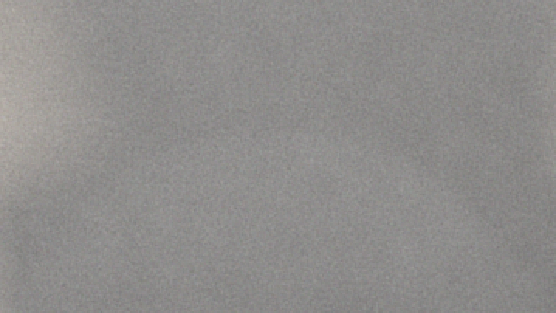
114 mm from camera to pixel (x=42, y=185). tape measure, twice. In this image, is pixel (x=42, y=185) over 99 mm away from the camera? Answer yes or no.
Yes.
